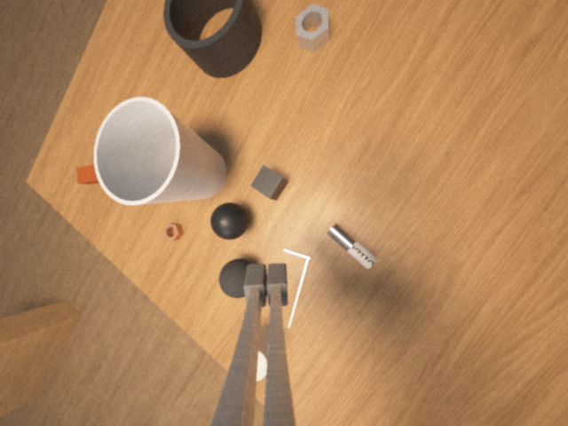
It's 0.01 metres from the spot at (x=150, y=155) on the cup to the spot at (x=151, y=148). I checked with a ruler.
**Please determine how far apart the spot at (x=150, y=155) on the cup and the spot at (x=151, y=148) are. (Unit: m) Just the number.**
0.01

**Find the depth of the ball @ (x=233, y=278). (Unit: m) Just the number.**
0.279

